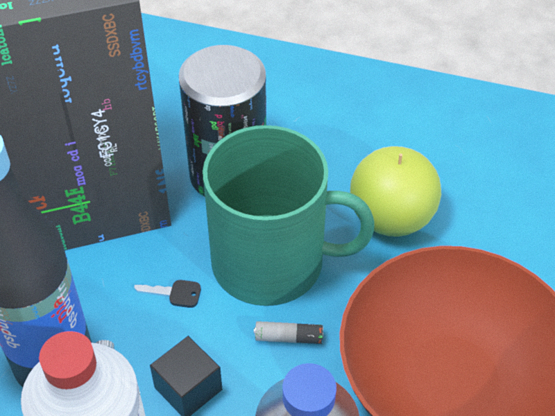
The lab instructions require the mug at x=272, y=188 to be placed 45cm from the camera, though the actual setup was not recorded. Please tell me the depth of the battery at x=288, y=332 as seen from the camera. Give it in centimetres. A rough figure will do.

69cm.

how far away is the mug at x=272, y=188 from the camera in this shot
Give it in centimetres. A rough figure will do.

75cm.

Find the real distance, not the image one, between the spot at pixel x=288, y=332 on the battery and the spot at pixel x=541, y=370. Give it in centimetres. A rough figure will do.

18cm.

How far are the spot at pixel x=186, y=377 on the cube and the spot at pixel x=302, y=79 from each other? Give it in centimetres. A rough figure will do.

34cm.

